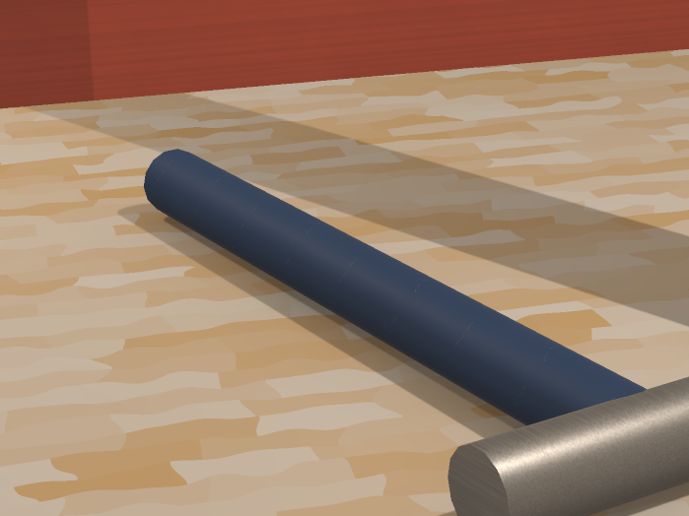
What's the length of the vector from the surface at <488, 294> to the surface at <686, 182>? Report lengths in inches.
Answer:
5.7 inches
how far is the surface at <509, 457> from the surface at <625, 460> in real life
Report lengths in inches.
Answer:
1.3 inches
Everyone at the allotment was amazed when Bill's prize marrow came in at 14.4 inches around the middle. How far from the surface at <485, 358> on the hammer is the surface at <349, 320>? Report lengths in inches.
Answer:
3.1 inches
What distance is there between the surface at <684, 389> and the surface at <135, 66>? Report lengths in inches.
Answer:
19.7 inches
